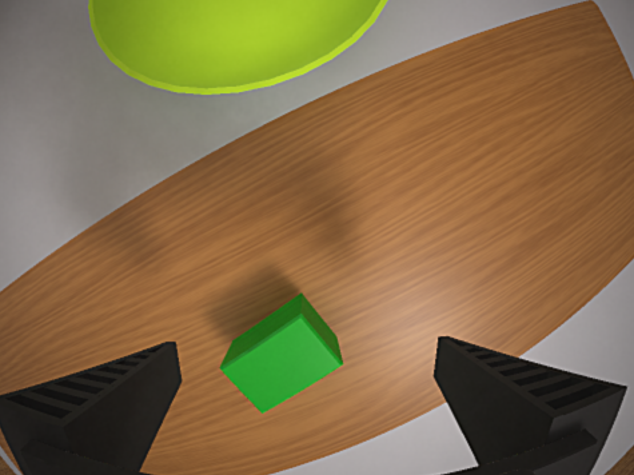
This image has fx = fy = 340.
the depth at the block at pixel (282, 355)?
15 cm
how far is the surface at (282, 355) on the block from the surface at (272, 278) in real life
4.7 cm
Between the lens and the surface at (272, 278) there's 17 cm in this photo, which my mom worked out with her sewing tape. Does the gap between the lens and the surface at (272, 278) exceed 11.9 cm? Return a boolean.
True
